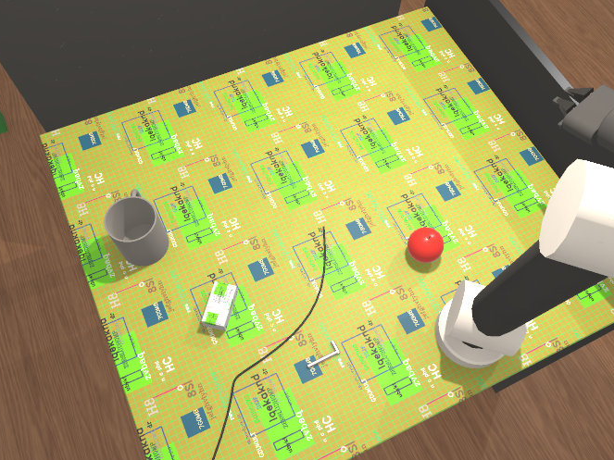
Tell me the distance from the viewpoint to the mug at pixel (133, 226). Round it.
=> Roughly 1.07 metres
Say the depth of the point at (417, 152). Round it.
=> Roughly 1.18 metres
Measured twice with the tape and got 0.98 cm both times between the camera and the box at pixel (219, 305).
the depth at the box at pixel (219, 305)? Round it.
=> Roughly 0.98 metres. The 0.98 cm figure must have the wrong number or unit.
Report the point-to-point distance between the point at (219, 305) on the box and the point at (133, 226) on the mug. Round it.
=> Roughly 0.25 metres
